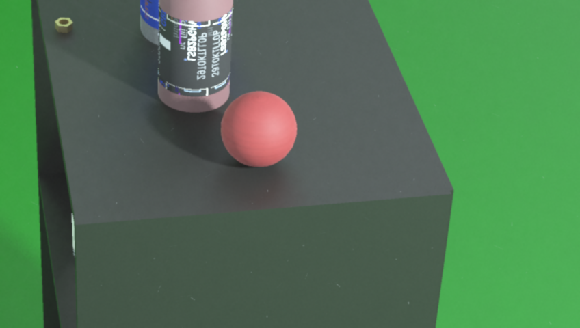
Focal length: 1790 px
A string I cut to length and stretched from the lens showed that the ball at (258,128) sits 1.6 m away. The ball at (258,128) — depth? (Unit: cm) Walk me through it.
Depth = 160.0 cm, as given
Answer: 160.0 cm
